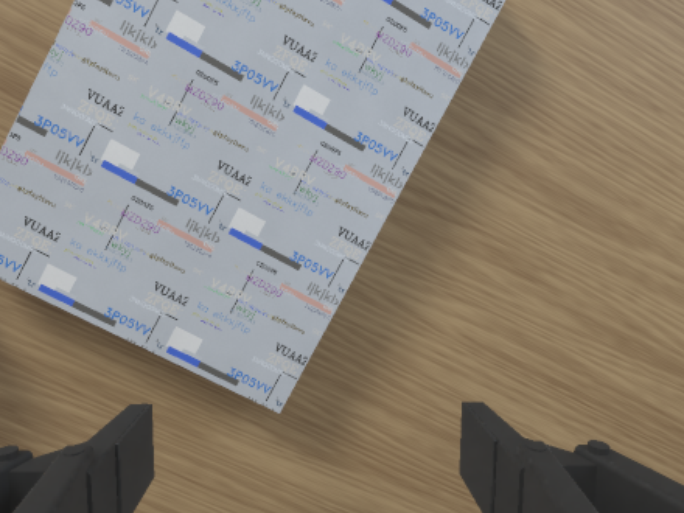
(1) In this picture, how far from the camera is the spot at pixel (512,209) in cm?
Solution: About 23.4 centimetres.
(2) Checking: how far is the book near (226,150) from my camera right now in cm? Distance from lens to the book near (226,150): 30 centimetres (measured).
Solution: 30 centimetres.
